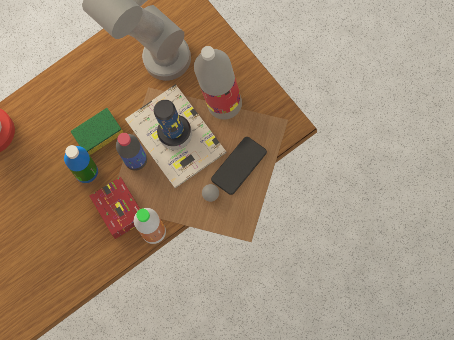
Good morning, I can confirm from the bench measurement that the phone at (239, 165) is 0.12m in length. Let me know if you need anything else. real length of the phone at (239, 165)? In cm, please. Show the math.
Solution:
True size = 12.0 cm (given)
There's nothing to calculate: the length is 12.0 cm.
